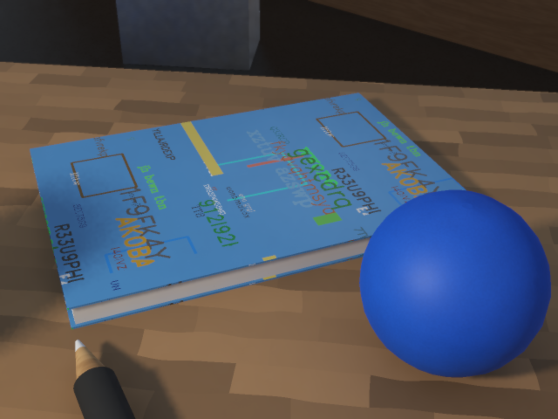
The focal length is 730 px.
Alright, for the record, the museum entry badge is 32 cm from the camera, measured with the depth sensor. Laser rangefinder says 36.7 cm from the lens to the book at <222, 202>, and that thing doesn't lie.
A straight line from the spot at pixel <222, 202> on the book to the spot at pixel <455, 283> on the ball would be 15.2 cm long.
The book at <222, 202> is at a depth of 36.7 cm.
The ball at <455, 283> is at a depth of 24.7 cm.
